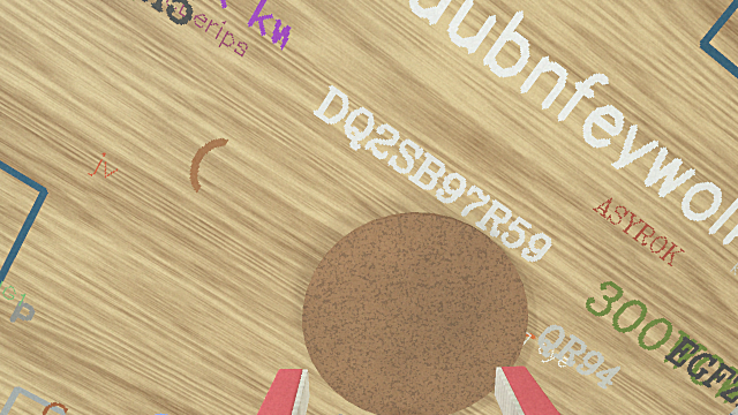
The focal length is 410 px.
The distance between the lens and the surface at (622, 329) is 0.18 meters.
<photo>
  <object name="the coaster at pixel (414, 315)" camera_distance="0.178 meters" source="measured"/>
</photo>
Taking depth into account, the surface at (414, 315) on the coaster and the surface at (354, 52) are 0.112 meters apart.
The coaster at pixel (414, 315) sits 0.178 meters from the camera.
